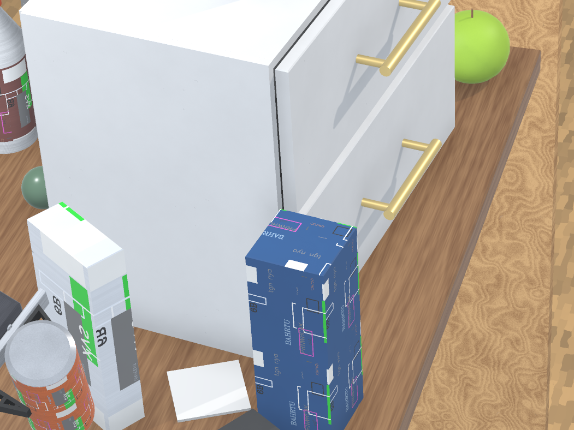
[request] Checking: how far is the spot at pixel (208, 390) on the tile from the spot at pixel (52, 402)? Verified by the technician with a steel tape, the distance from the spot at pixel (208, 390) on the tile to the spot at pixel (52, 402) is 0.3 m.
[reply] It comes to 0.3 m.
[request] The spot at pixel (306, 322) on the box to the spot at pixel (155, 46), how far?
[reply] I get 0.26 m.
